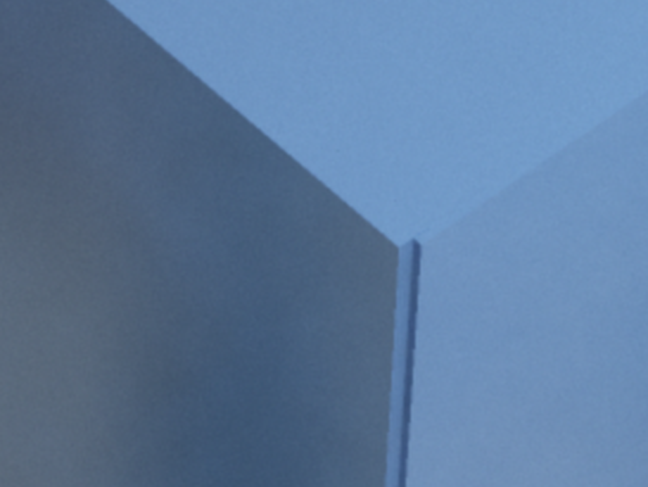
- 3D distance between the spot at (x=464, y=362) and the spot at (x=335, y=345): 4.3 cm
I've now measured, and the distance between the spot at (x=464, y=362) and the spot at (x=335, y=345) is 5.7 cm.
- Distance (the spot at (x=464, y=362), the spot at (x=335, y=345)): 5.7 cm
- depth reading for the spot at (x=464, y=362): 151.1 cm
